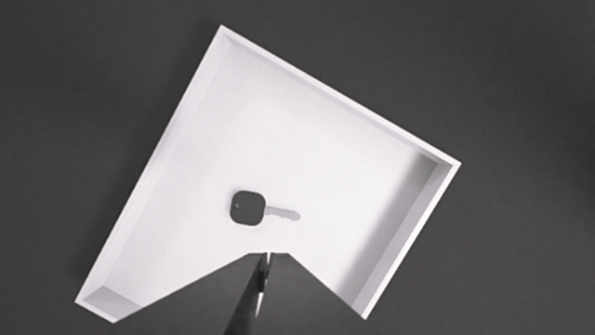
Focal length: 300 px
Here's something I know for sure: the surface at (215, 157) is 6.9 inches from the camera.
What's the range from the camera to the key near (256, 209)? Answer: Approximately 6.9 inches.
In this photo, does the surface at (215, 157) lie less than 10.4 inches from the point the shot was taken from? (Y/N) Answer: Y.
